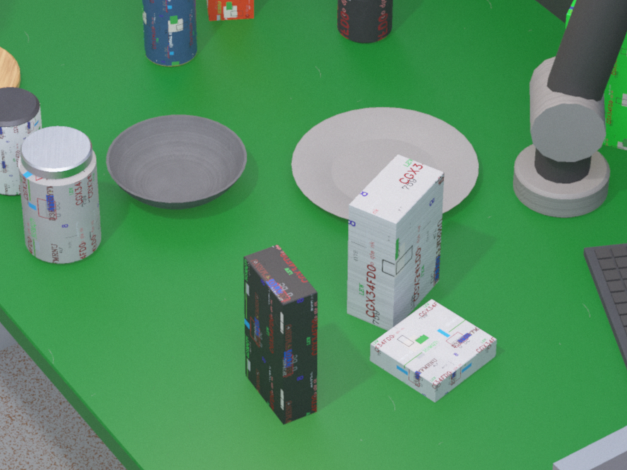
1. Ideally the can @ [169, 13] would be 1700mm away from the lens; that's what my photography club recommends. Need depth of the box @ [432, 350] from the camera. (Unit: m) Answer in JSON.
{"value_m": 2.72}
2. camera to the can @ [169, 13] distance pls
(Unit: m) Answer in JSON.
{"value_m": 3.09}
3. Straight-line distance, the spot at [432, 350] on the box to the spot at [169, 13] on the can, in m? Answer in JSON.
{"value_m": 0.62}
